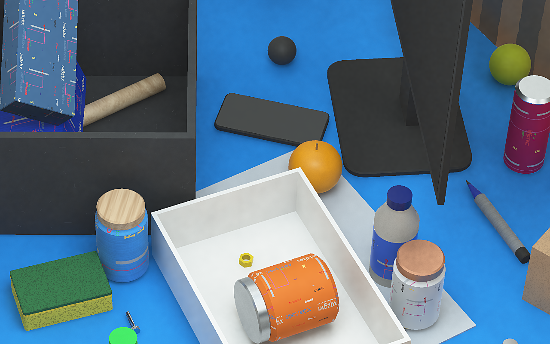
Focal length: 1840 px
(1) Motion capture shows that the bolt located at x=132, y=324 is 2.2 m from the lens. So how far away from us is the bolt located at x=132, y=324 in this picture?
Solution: 2.2 m.
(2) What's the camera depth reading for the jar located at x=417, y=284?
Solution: 2.15 m.
